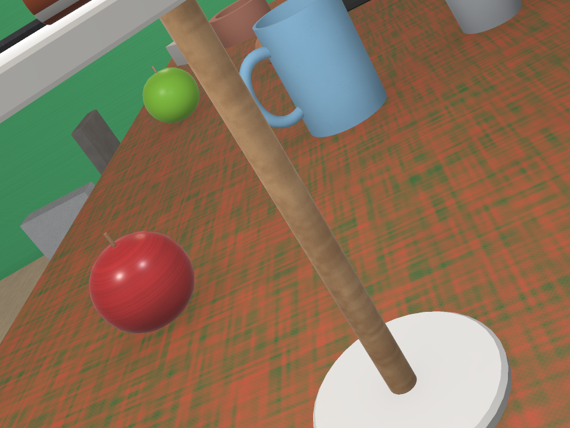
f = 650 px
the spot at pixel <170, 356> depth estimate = 39 centimetres
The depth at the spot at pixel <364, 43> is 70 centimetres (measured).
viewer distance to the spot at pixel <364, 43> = 70 centimetres
